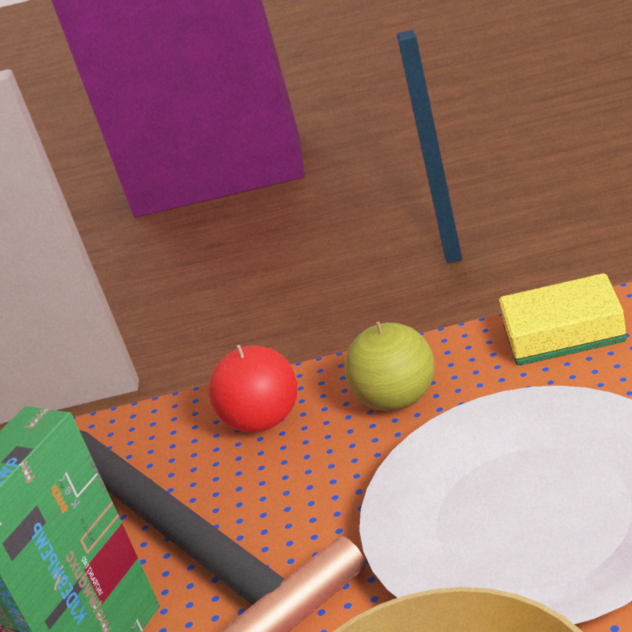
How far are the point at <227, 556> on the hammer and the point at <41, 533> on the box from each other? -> A straight line from the point at <227, 556> on the hammer to the point at <41, 533> on the box would be 13.5 centimetres long.
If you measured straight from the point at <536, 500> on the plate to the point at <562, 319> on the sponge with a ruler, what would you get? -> Straight-line distance, the point at <536, 500> on the plate to the point at <562, 319> on the sponge: 17 centimetres.
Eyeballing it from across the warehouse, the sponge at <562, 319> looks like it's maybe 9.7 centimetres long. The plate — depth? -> The scene depth at the plate is 80.3 centimetres.
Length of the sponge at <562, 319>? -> The overall length of the sponge at <562, 319> works out to 8.9 centimetres.
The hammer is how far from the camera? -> In camera coordinates, the hammer has a depth of 78.4 centimetres.
